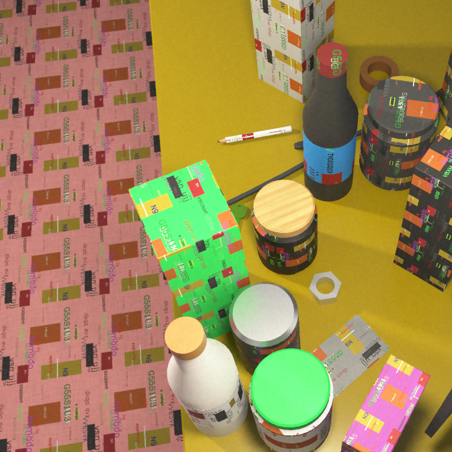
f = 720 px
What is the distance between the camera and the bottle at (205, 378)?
602mm
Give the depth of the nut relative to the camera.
819mm
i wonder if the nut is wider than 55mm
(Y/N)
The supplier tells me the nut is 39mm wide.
N
